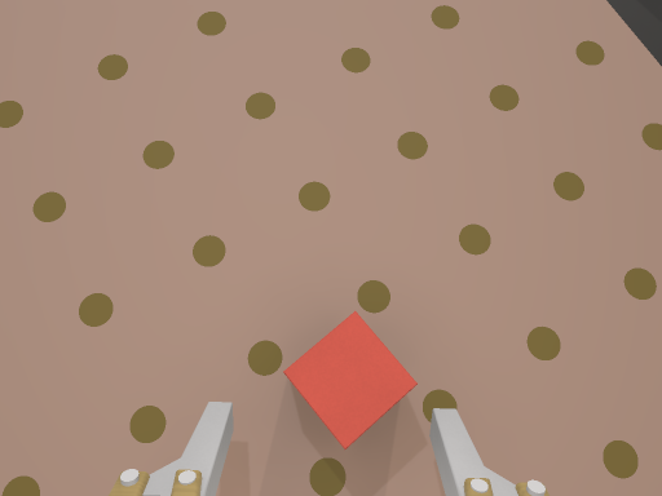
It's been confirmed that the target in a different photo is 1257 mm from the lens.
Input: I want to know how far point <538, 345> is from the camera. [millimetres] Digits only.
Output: 197
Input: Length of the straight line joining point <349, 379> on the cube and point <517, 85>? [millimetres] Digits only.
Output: 153
